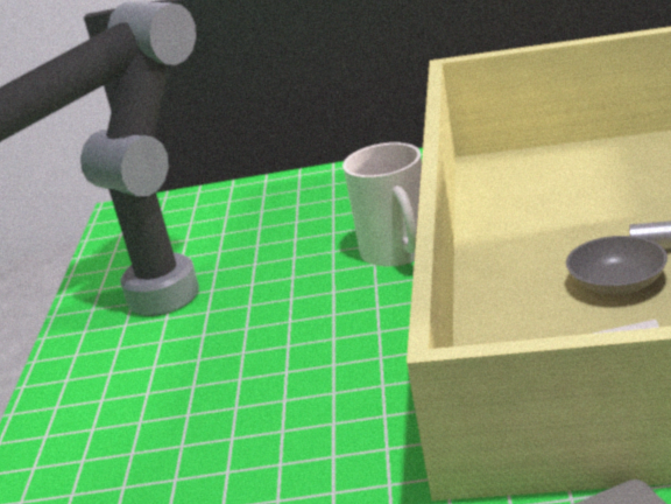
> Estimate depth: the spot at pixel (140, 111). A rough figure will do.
1.04m.
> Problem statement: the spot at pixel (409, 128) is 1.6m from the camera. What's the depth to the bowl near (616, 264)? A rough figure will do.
1.03m.
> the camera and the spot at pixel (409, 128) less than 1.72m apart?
Yes.
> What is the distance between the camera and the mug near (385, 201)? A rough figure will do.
1.09m.
